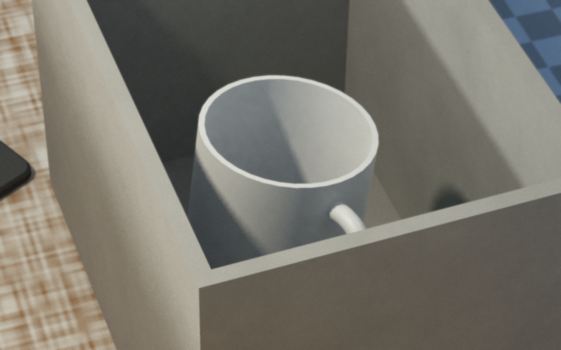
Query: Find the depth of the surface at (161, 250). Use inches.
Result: 34.4 inches
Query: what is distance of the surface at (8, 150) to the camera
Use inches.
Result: 46.3 inches
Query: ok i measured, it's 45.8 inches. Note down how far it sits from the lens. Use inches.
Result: 45.8 inches
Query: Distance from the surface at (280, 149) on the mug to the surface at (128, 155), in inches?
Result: 5.4 inches
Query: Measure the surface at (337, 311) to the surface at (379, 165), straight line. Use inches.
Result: 12.1 inches
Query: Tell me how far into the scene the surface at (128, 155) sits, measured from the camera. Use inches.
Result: 34.9 inches
